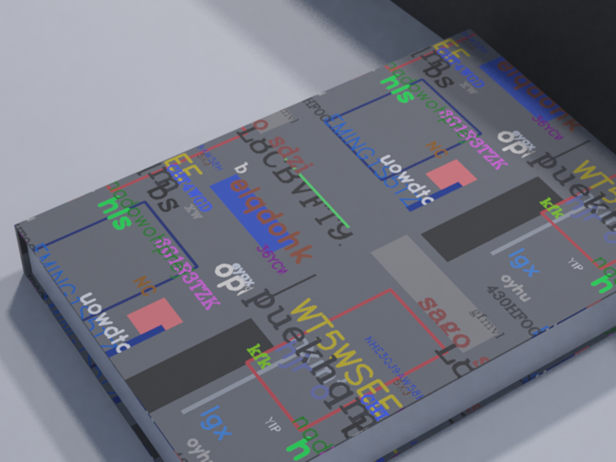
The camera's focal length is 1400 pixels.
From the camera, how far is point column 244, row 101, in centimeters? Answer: 48.9 centimetres.
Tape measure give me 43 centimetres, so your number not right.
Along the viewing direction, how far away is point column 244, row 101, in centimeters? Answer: 43 centimetres.
